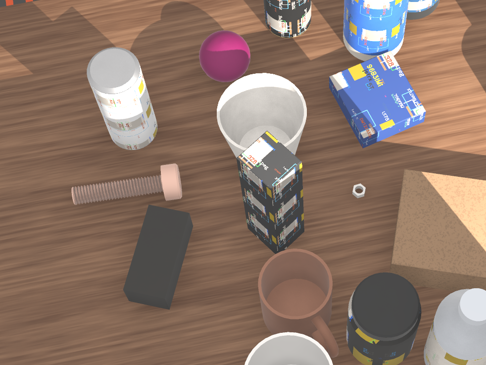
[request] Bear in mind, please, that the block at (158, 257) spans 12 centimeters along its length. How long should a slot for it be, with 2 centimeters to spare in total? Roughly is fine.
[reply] 14 centimeters.
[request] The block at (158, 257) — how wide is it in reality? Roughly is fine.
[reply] 6 centimeters.
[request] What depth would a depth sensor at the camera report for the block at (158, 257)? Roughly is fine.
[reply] 130 centimeters.
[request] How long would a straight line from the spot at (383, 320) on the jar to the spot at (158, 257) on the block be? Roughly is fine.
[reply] 30 centimeters.
